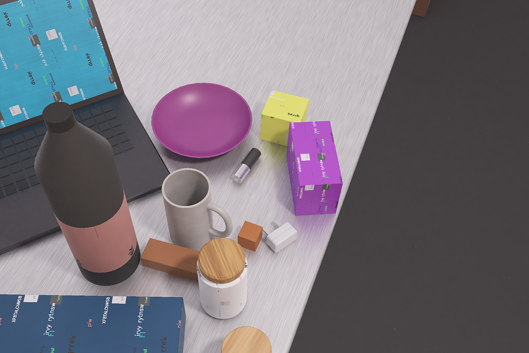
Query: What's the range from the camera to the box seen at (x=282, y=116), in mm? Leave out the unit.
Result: 957
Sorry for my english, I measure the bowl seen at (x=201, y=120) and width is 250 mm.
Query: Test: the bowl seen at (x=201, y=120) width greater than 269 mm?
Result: No
